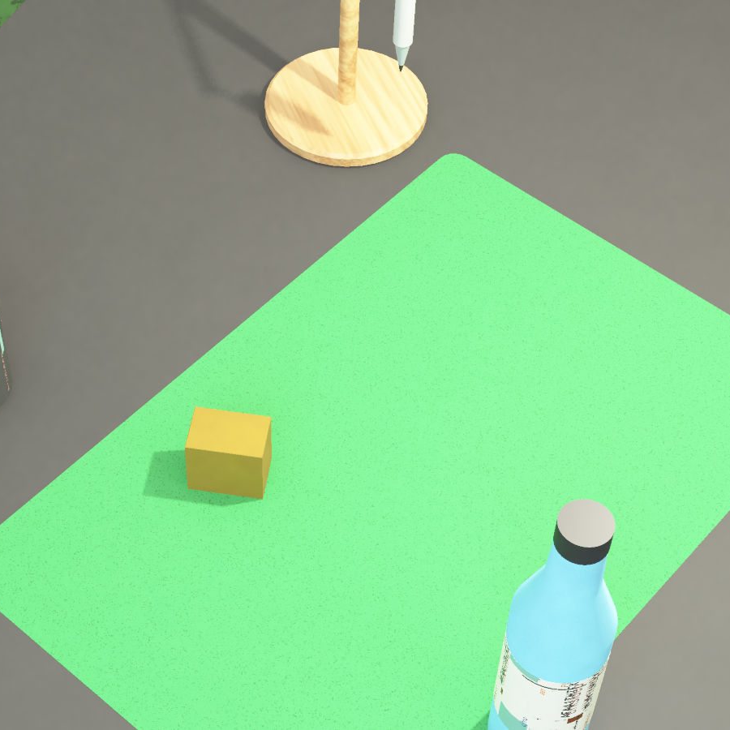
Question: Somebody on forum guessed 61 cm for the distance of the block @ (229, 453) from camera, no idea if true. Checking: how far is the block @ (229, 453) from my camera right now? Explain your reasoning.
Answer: Real size ≈ 5.8 cm
Edge pixels: (185, 446), (271, 458)
Apparent size = sqrt((271 - 185)^2 + (458 - 446)^2) = 87 px
Focal length ≈ 1750 px
Depth = focal length * real size / apparent size = 1750 * 5.8 / 87 = 116.7 cm
